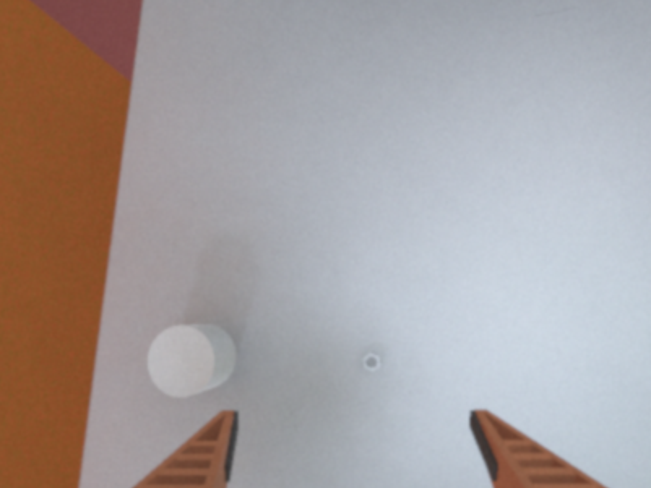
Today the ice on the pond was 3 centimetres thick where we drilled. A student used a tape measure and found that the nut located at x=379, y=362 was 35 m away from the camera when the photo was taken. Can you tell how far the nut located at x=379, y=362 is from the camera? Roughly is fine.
It looks closer to 35 centimetres, so I'd double-check that 35 m.
